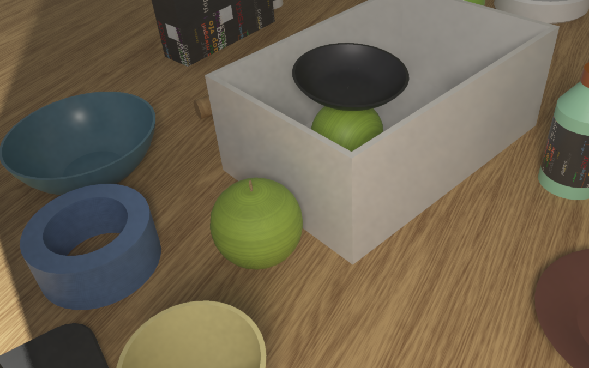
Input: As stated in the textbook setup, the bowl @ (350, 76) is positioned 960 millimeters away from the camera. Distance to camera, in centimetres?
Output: 96
